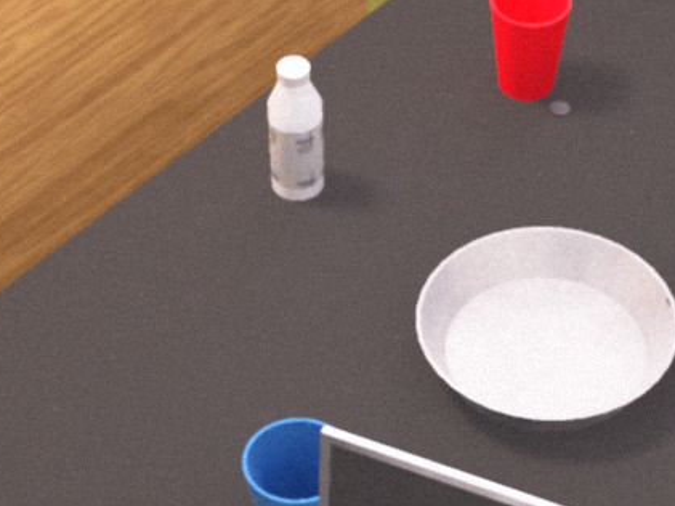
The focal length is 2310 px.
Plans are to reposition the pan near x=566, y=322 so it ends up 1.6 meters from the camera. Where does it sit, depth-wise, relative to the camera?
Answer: In camera coordinates, the pan near x=566, y=322 has a depth of 2.1 meters.
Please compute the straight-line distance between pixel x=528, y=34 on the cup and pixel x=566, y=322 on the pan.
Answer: Between pixel x=528, y=34 on the cup and pixel x=566, y=322 on the pan, the distance is 0.3 meters.
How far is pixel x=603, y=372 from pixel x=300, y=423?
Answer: The straight-line distance between pixel x=603, y=372 and pixel x=300, y=423 is 0.3 meters.
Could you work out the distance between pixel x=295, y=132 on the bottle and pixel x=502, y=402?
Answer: From pixel x=295, y=132 on the bottle to pixel x=502, y=402 it is 0.3 meters.
